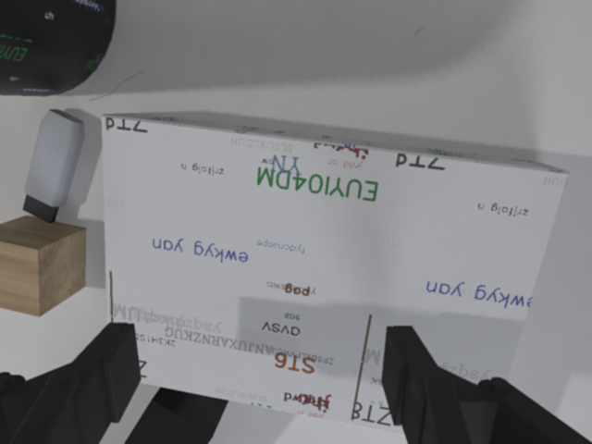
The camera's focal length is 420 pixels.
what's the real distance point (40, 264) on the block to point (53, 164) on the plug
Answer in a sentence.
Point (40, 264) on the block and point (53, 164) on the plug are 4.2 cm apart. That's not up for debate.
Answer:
I get 4.2 cm.
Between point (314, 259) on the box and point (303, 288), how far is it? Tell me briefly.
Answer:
1.2 cm
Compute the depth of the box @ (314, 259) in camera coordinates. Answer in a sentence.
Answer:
The depth is 15.1 cm.
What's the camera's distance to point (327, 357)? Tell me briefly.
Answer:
16.1 cm from the camera.
